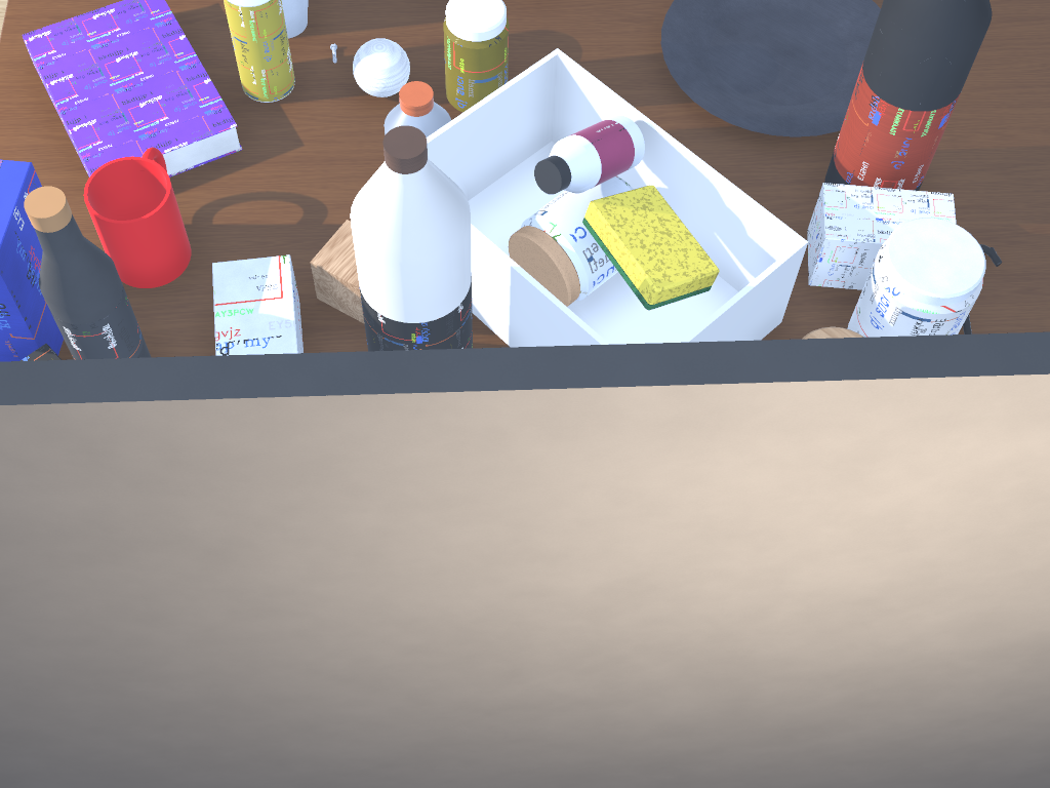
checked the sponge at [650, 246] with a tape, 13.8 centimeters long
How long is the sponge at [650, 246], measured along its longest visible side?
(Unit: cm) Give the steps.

Physical size = 13.8 cm (from the question)
Answer: 13.8 cm
